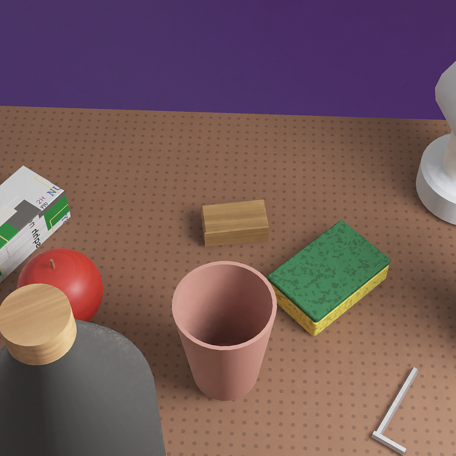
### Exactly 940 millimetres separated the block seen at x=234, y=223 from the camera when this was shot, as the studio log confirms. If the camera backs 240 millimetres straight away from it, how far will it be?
1180 millimetres

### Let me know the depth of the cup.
847 millimetres

